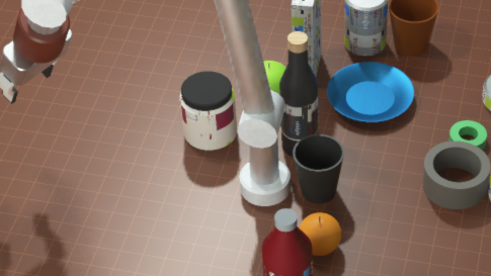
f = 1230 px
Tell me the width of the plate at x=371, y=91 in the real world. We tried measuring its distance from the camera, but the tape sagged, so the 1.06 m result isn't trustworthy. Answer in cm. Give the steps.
Distance from the camera: about 208.8 cm
Opposite edges: (327, 92), (413, 92)
Size in pixels = 413 - 327 = 86 px
Real size = distance from the camera * size in pixels / focal length = 208.8 * 86 / 1230 = 14.6 cm
